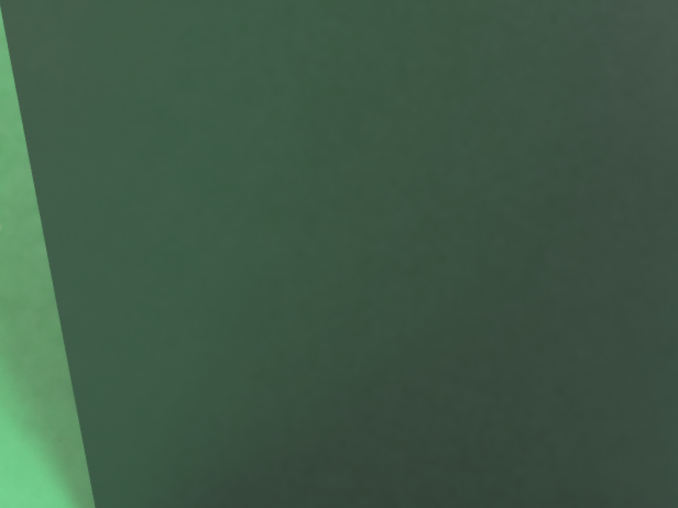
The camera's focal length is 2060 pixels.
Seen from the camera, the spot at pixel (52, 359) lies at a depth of 47 centimetres.
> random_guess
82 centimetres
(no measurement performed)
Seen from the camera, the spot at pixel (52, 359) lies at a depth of 47 centimetres.
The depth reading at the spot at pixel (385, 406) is 39 centimetres.
